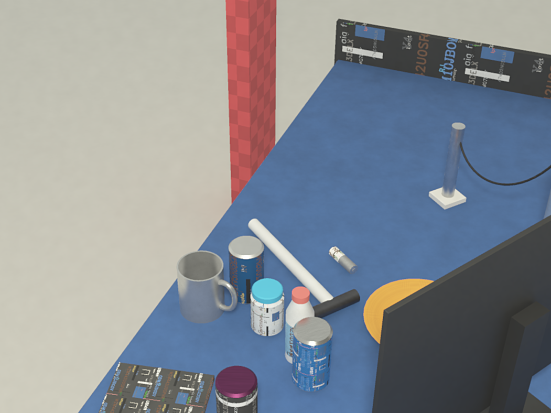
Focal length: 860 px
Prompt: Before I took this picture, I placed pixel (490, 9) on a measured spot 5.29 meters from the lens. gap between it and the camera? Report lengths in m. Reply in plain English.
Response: The camera is 5.29 meters from pixel (490, 9).

